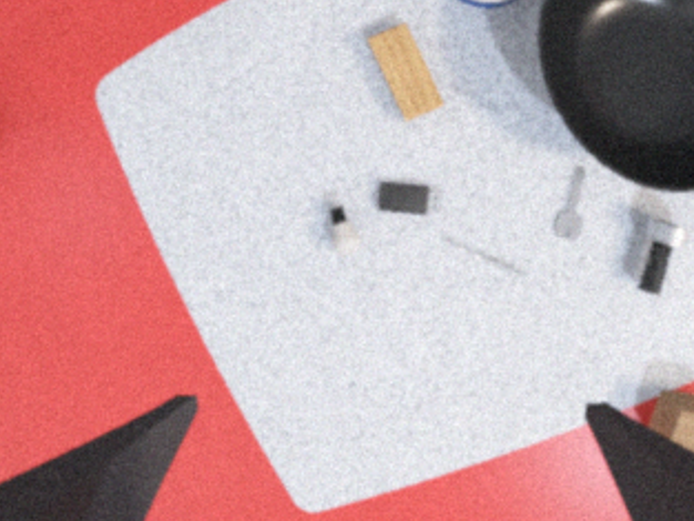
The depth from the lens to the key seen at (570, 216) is 345 mm.
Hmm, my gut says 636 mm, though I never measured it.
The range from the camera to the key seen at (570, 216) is 345 mm.
